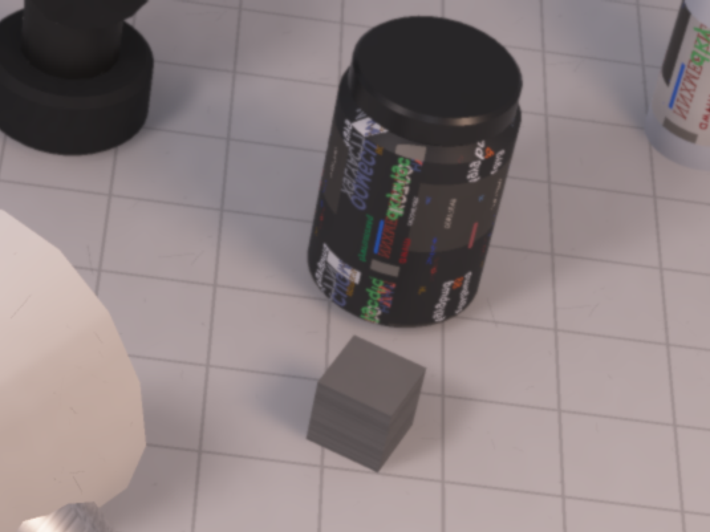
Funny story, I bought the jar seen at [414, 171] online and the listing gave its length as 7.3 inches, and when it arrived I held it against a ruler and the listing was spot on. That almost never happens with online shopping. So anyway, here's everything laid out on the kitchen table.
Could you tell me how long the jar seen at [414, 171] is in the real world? 7.3 inches.
